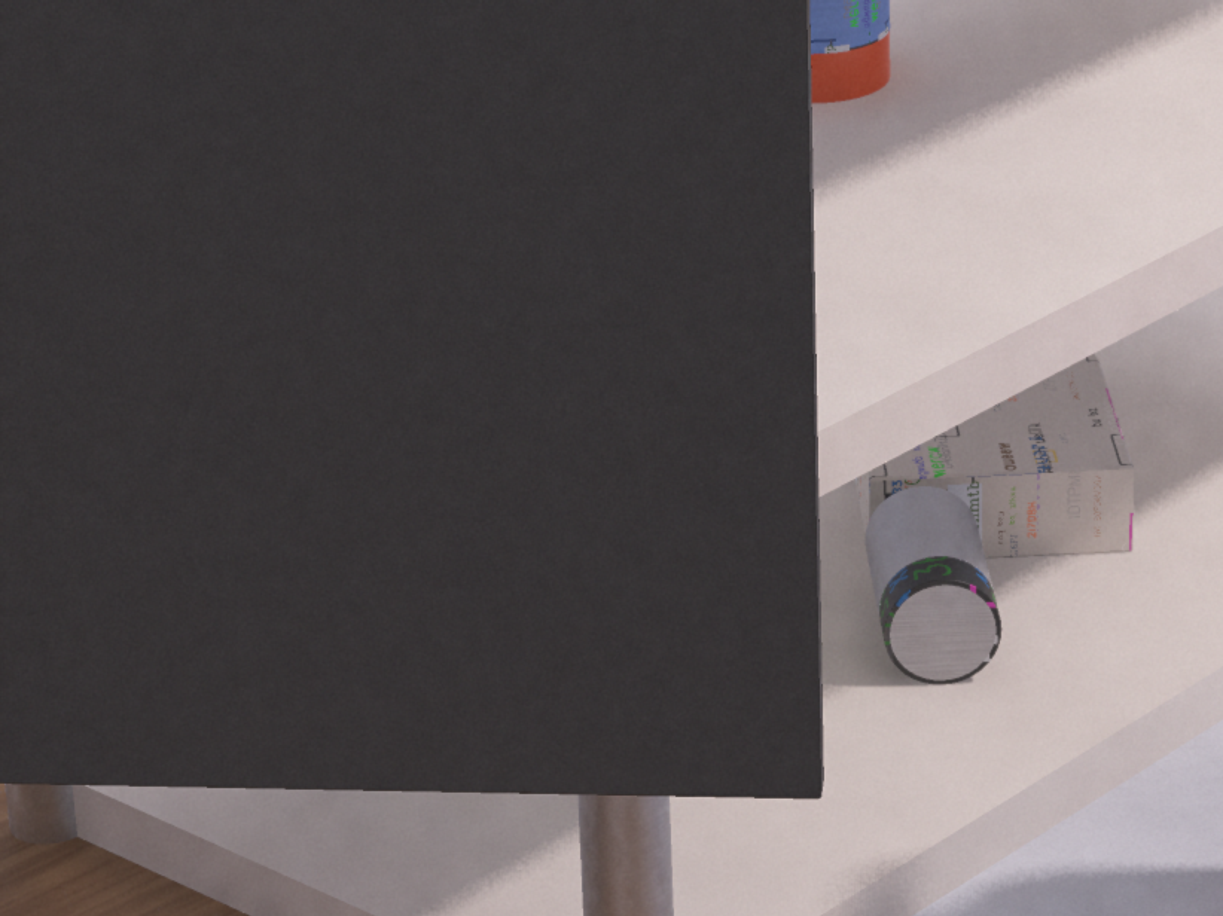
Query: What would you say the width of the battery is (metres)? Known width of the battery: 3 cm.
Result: 0.03 m.
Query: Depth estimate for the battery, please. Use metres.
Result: About 1.22 m.
